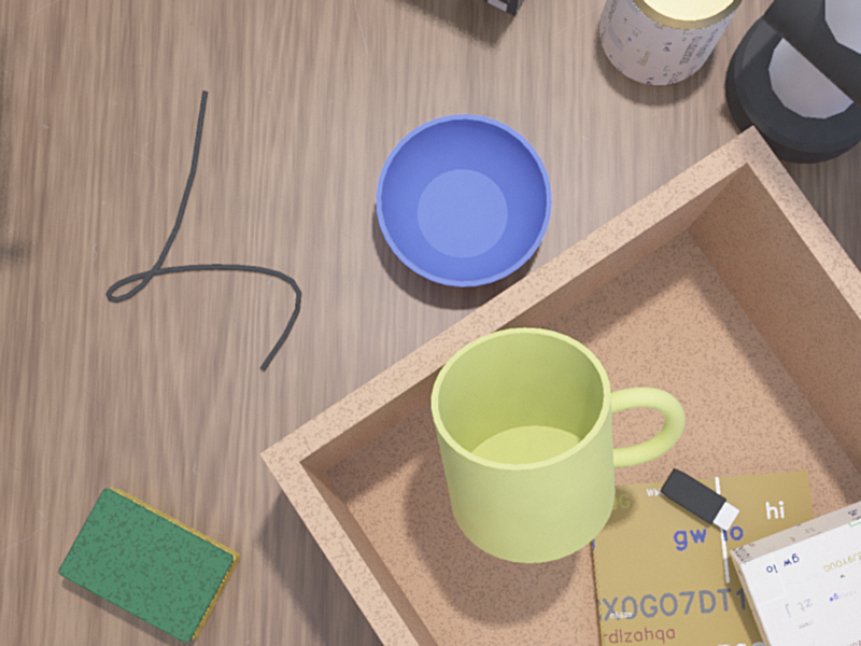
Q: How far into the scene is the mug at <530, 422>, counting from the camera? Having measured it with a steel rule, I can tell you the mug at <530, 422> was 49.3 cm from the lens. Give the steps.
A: Depth = 49.3 cm (as stated)
No estimate is needed, so the answer is 49.3 cm.
